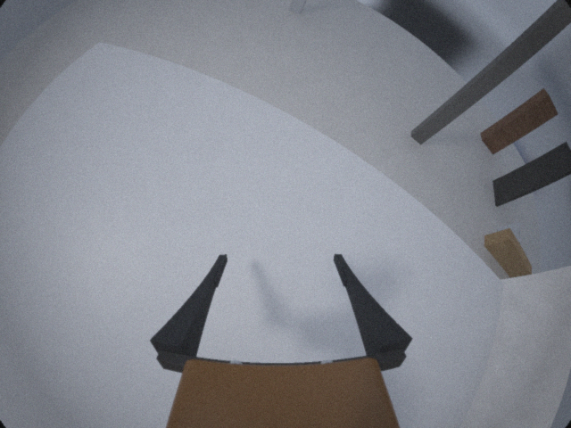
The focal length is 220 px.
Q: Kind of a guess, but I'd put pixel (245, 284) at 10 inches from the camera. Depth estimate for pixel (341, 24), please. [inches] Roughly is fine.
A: 65 inches
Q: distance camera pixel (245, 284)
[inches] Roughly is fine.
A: 8 inches
